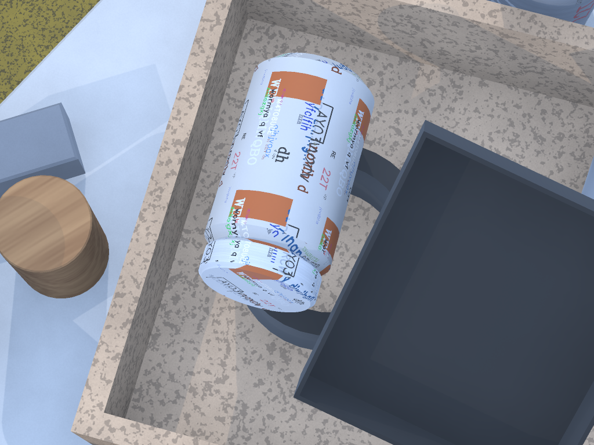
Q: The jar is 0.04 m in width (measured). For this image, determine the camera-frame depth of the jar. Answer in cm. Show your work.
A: True size ≈ 4.0 cm (as stated)
Edge pixels: (226, 162), (348, 200)
Size in the image = √((348 - 226)² + (200 - 162)²) = 128 px
Focal length ≈ 1330 px
Depth = focal length × true size / size in the image = 1330 × 4.0 / 128 = 41.6 cm
